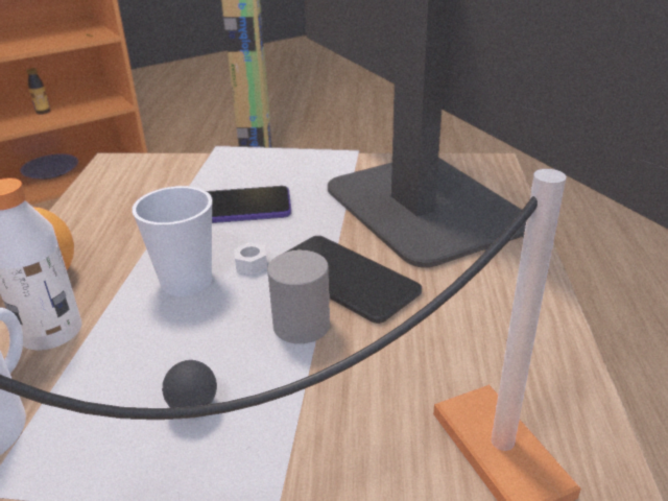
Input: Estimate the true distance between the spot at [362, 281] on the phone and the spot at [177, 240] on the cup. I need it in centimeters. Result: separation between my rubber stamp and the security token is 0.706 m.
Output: 18.1
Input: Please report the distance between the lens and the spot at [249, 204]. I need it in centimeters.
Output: 76.9
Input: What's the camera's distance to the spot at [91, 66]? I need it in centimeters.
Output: 226.3
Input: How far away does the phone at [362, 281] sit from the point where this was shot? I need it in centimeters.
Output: 63.2
